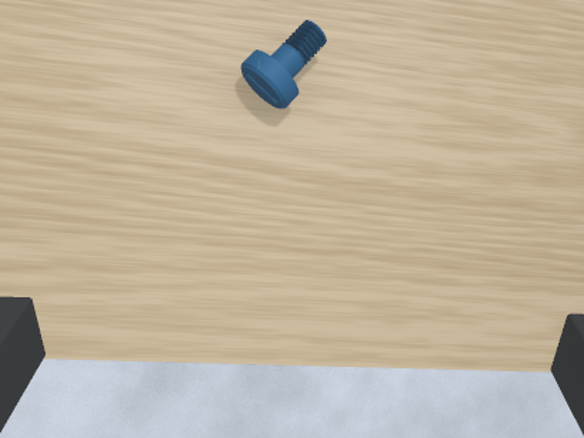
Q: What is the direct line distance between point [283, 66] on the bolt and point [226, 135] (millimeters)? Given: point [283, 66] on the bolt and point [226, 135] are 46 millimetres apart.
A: 46 millimetres.
